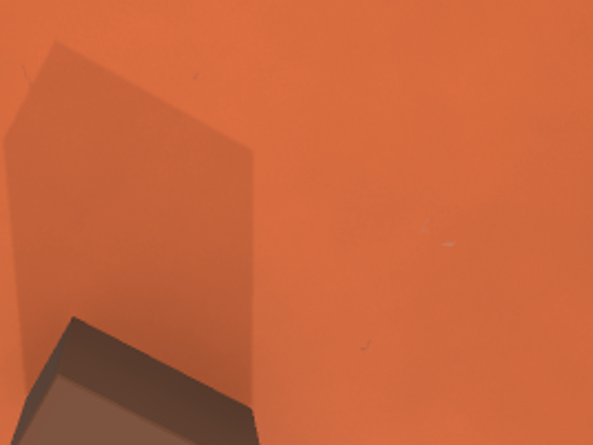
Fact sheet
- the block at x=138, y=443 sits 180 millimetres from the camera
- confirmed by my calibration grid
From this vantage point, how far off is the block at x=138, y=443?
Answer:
180 millimetres
